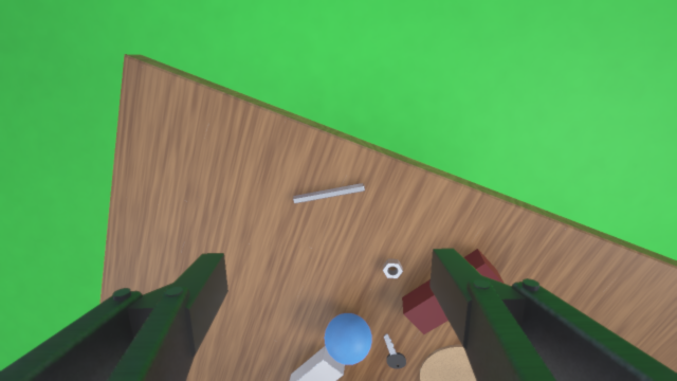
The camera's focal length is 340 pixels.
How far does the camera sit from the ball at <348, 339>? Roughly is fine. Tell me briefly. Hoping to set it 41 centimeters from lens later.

Somewhere near 38 centimeters.

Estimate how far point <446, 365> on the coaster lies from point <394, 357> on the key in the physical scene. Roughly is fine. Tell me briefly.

Straight line: 7 centimeters.

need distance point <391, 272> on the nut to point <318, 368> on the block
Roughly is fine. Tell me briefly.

That's roughly 16 centimeters.

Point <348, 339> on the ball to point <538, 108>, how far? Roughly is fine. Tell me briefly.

~85 centimeters

